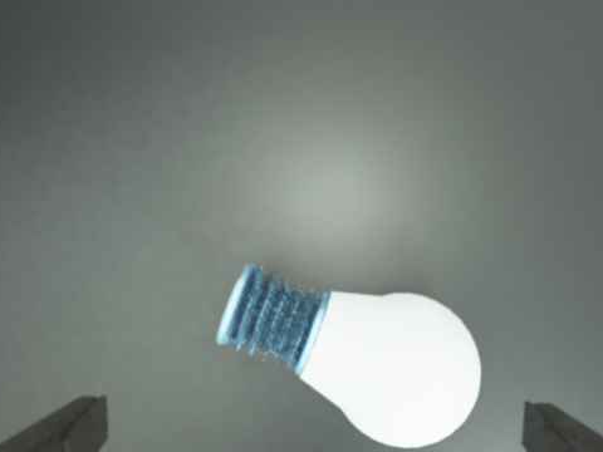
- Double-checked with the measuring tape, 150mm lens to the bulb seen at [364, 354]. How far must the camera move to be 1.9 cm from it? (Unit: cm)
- 13.1 cm.
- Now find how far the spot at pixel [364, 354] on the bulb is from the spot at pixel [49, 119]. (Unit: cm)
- 13.9 cm.
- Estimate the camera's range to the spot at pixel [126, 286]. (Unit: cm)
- 19.5 cm.
